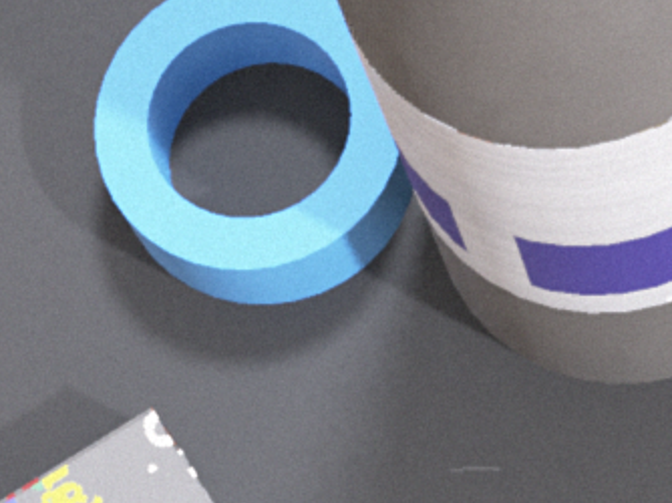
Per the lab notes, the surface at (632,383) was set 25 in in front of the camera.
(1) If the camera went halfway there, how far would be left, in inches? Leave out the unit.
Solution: 12.5
